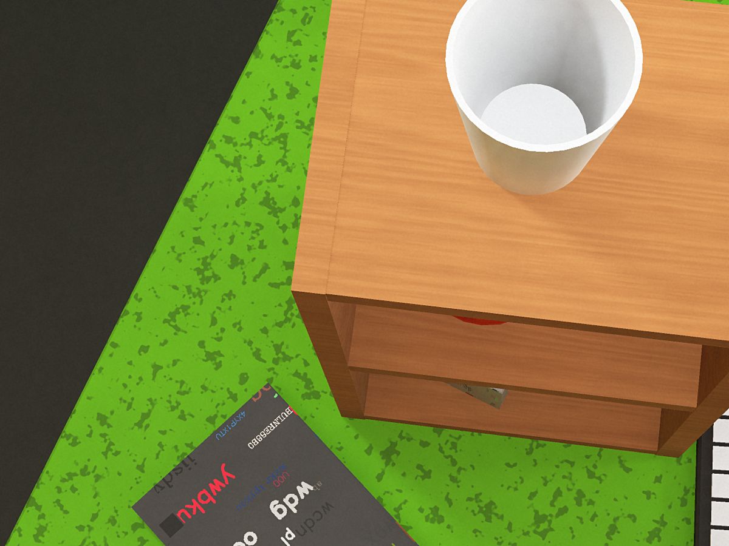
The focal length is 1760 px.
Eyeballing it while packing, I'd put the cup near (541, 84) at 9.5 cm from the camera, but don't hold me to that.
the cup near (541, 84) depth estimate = 85.9 cm
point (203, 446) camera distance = 123.1 cm
